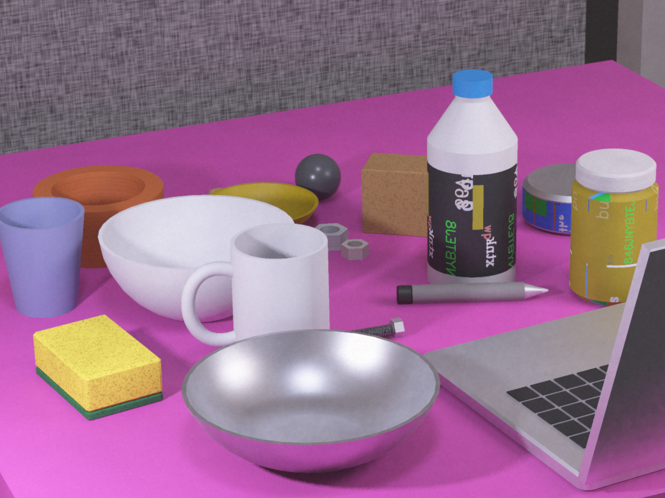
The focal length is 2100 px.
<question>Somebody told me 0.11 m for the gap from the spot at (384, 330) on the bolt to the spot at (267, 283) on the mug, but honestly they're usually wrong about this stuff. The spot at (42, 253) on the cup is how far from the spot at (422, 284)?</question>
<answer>0.29 m</answer>
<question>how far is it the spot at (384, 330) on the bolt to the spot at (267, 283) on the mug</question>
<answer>0.13 m</answer>
